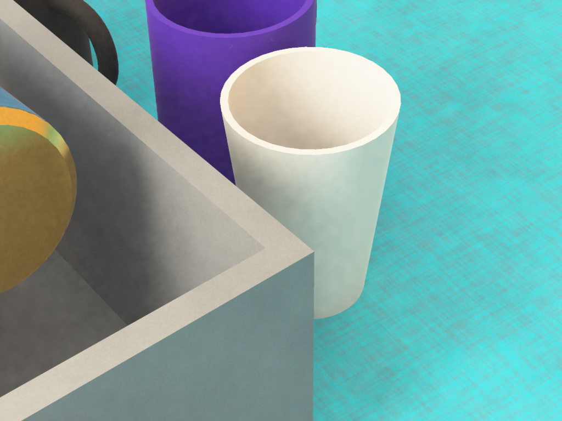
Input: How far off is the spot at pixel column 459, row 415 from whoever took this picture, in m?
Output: 0.443 meters
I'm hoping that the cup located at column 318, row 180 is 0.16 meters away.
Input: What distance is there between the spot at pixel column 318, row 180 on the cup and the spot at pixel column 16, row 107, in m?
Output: 0.121 meters
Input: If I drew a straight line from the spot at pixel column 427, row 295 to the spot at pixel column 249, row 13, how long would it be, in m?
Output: 0.153 meters
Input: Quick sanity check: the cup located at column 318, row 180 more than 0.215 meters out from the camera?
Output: yes
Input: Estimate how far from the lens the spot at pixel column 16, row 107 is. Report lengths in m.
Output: 0.343 meters
